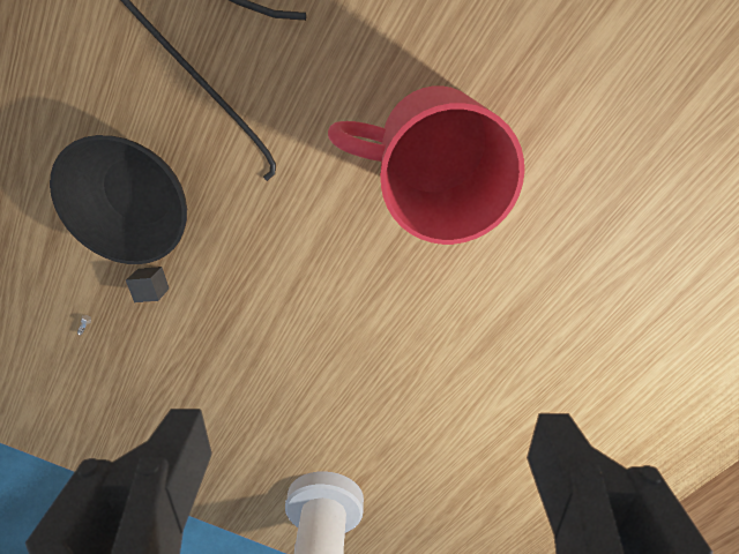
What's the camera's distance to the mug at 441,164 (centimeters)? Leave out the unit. 35.8
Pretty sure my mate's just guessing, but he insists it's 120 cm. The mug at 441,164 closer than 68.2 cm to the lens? Yep.
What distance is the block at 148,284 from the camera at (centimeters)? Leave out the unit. 39.4
